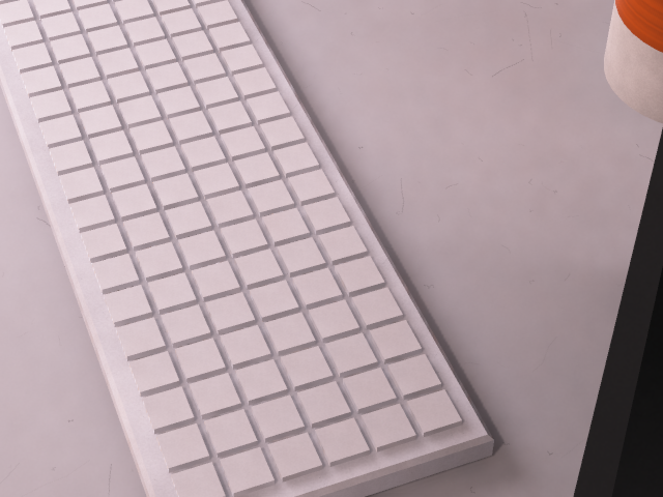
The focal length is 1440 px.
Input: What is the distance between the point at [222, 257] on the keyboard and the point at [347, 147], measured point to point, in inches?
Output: 4.1
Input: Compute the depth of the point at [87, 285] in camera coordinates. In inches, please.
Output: 23.6
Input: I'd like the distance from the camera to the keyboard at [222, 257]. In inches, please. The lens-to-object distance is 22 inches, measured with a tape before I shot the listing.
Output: 22
